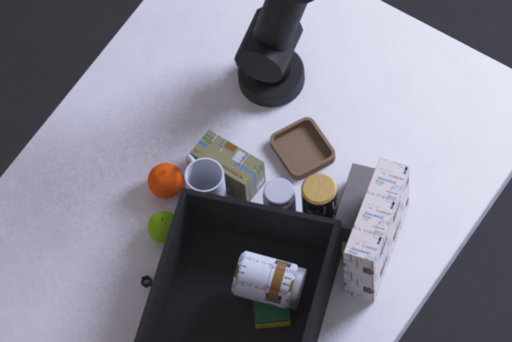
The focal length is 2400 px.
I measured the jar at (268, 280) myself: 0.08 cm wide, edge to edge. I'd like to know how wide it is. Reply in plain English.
That 0.08 cm doesn't fit this picture. I'd estimate 0.08 meters.

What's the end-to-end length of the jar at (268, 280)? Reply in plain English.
My estimate is 0.12 meters.

